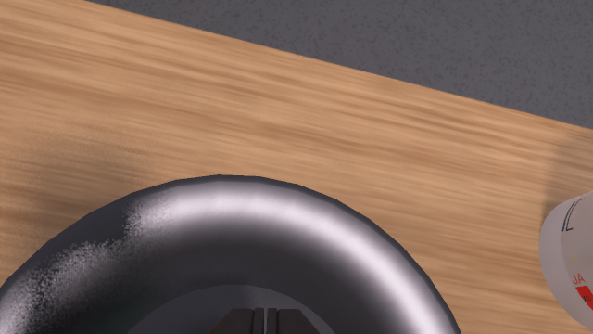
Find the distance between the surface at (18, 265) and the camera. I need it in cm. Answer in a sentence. The depth is 17.6 centimeters.
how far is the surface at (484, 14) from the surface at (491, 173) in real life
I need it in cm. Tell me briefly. Looks like 127.1 centimeters.
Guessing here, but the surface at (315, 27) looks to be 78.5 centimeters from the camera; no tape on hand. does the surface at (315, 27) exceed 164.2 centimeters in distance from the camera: Nope.
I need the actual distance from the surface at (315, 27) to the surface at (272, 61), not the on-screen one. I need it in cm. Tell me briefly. About 101.8 centimeters, straight-line.
